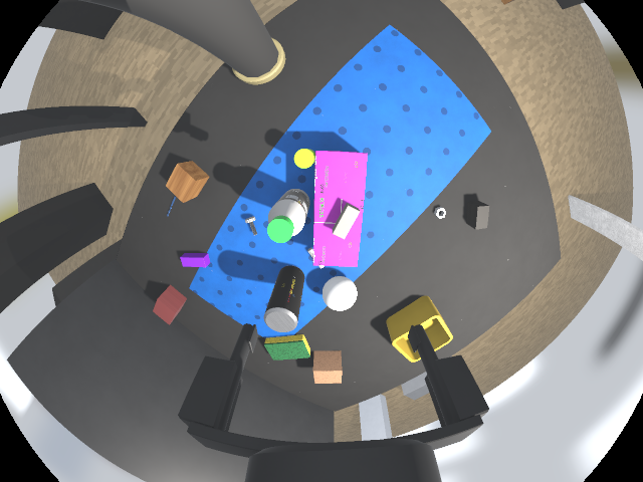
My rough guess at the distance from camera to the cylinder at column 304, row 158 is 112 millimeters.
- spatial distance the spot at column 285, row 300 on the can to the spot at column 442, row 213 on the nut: 320 millimeters.
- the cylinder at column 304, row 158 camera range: 282 millimeters.
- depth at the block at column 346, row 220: 303 millimeters.
